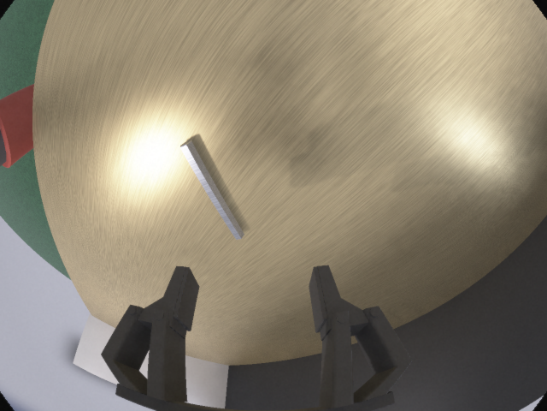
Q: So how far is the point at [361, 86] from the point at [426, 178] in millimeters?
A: 91 millimetres
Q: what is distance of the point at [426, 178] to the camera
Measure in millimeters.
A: 128 millimetres
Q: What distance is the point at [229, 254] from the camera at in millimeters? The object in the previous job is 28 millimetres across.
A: 187 millimetres
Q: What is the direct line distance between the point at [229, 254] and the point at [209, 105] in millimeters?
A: 133 millimetres
